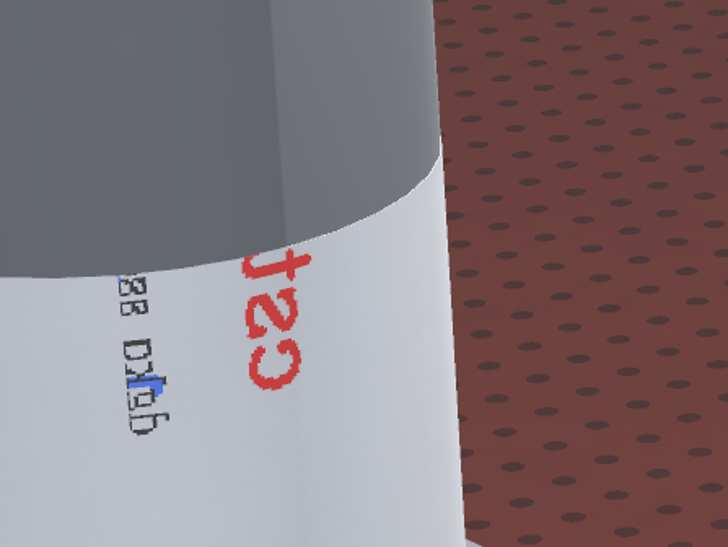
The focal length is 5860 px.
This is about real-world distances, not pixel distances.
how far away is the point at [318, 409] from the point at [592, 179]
approx. 285.3 cm
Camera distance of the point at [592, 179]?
approx. 360.4 cm
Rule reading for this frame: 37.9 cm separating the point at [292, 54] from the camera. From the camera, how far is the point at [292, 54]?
37.9 cm
